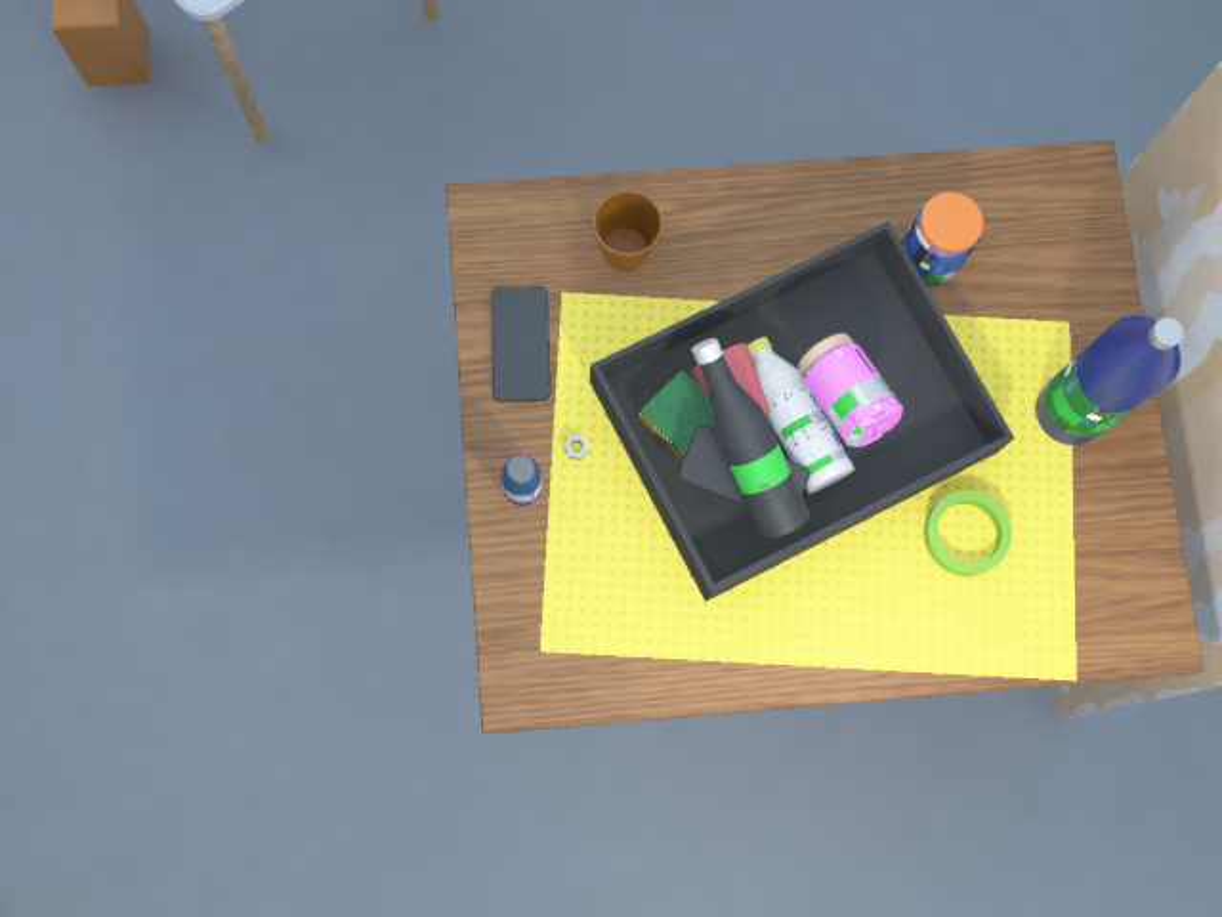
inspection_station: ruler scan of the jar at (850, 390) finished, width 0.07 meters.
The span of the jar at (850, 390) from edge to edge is 0.07 meters.
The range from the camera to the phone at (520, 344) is 1.81 meters.
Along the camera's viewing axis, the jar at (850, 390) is 1.68 meters out.
